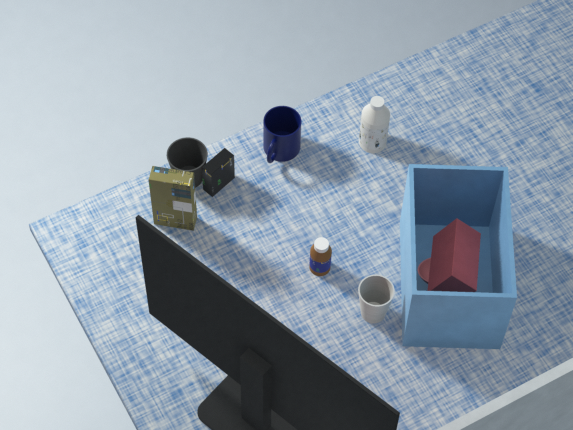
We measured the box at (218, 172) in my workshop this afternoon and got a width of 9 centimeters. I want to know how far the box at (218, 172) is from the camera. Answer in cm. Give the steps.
Real span = 9.0 cm (from the question)
Opposite edges: (203, 185), (234, 158)
Apparent span = √((234 − 203)² + (185 − 158)²) = 41 px
Focal length ≈ 1390 px
Distance = focal length × real span / apparent span = 1390 × 9.0 / 41 = 305.1 cm
